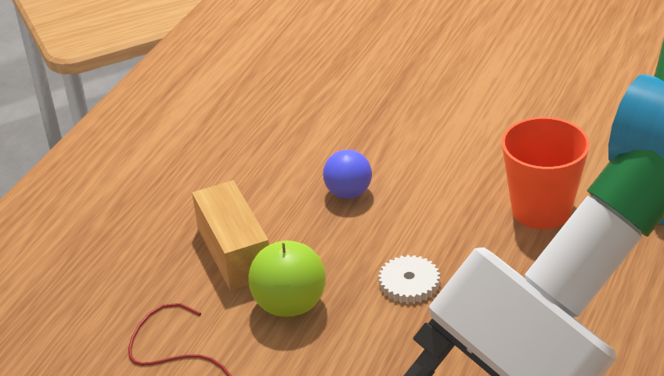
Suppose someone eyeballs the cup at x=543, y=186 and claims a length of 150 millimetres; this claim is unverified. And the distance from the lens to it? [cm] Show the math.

True size: about 10.9 cm
Opposite edges: (545, 117), (545, 229)
Apparent size = 229 - 117 = 112 px
Focal length: about 1260 px
Depth = focal length * true size / apparent size = 1260 * 10.9 / 112 = 122.6 cm
